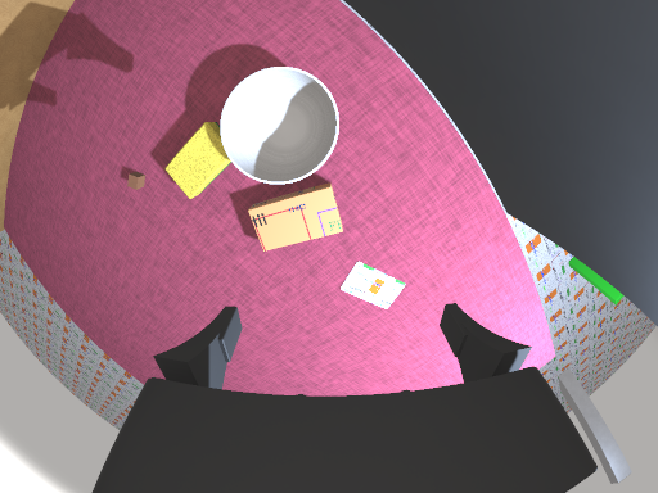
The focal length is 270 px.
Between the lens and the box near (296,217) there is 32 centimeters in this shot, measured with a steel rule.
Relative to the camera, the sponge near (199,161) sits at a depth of 29 centimeters.
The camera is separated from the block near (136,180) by 30 centimeters.
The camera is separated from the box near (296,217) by 32 centimeters.
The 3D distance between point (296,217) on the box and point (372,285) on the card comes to 16 centimeters.
